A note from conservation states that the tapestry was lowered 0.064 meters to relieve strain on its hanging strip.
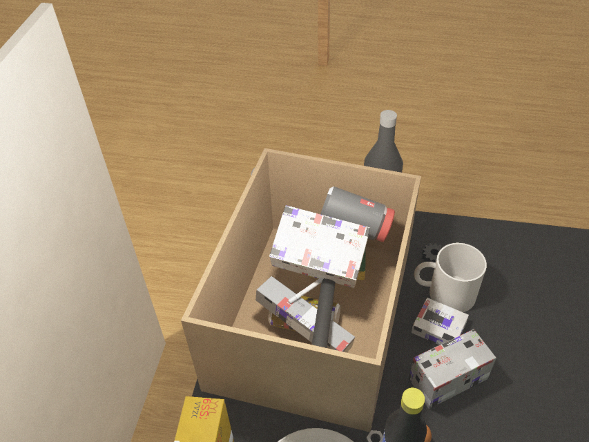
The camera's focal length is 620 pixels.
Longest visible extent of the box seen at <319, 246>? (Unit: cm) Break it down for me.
Depth ~ 107.7 cm
Endpoints: (276, 234), (361, 257)
Span in the image = sqrt((361 - 276)**2 + (257 - 234)**2) = 88 px
Actual span = depth * span in the image / focal length = 107.7 * 88 / 620 = 15.3 cm
